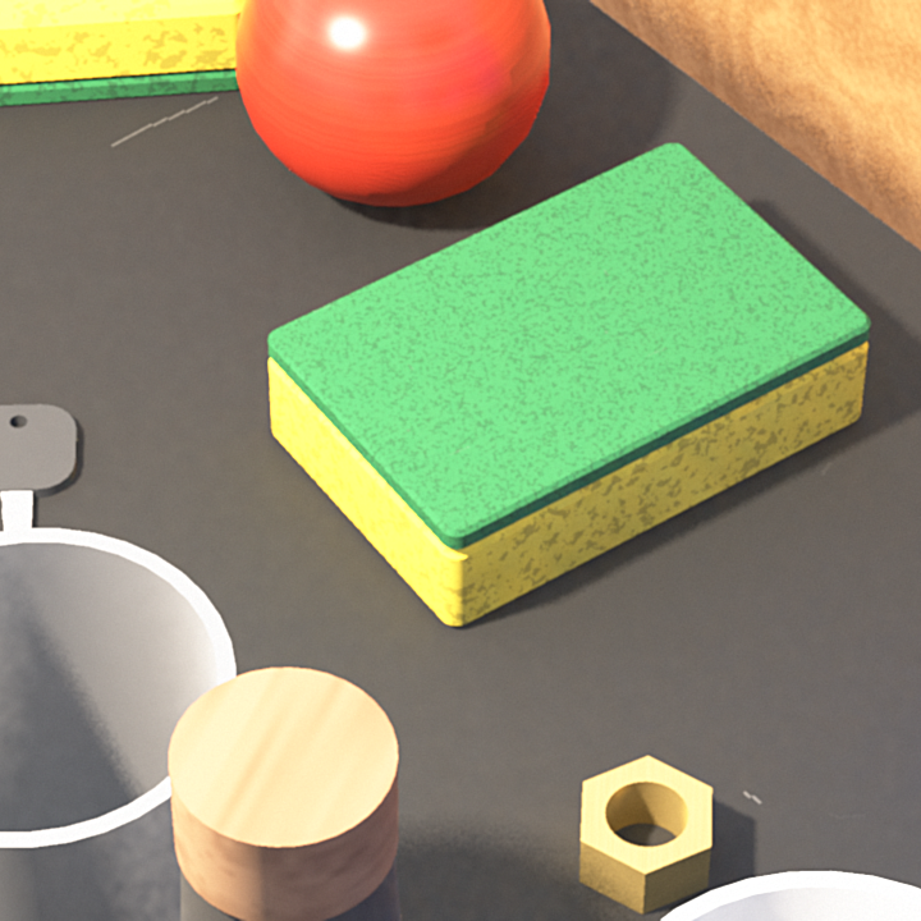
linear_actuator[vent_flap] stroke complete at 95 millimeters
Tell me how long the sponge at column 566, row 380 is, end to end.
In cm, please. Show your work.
Distance from the camera ≈ 86.0 cm
Endpoints: (331, 497), (799, 253)
Size in the image = √((799 − 331)² + (497 − 253)²) = 528 px
Focal length ≈ 3940 px
Real size = distance from the camera × size in the image / focal length = 86.0 × 528 / 3940 = 11.5 cm
